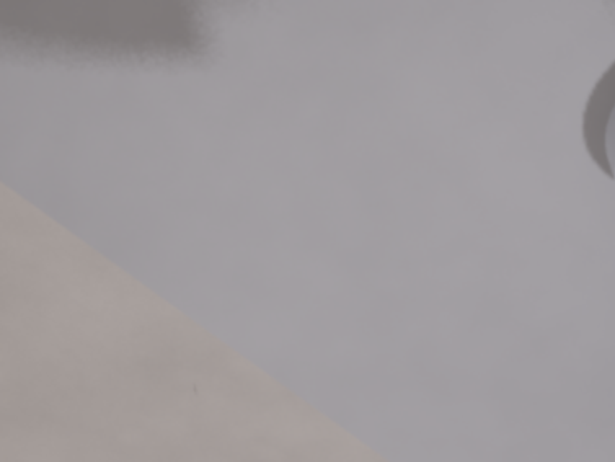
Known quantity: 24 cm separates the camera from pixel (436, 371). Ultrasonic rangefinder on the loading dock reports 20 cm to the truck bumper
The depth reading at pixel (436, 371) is 24 cm.
